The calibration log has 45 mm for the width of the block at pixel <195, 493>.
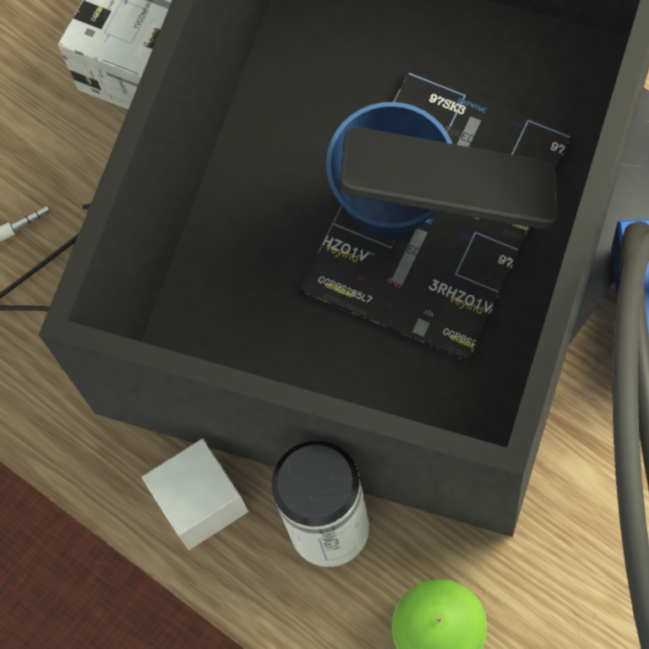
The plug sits 1181 mm from the camera.
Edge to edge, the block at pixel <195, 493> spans 45 mm.
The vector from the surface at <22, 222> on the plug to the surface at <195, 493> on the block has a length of 247 mm.
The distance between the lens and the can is 987 mm.
